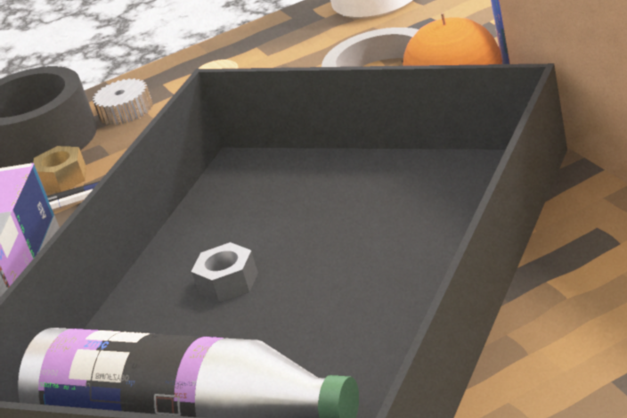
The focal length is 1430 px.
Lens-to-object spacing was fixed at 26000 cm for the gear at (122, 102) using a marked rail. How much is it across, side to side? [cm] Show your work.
26000 cm can't be right, so I'll go by the picture.
Depth ≈ 126.4 cm
Edges: (96, 110), (149, 93)
Apparent size = √((149 - 96)² + (110 - 93)²) = 56 px
Actual size = depth × apparent size / focal length = 126.4 × 56 / 1430 = 4.9 cm
